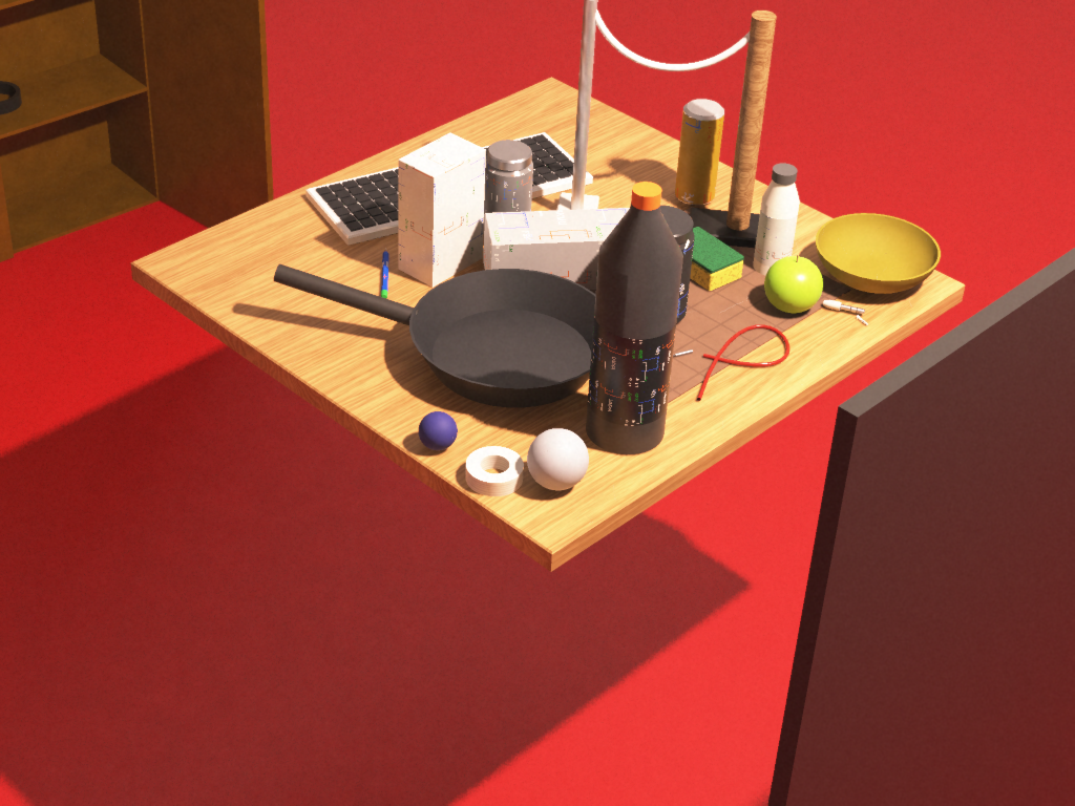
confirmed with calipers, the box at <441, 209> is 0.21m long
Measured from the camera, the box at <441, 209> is 2.73m away.
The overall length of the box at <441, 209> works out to 0.21m.
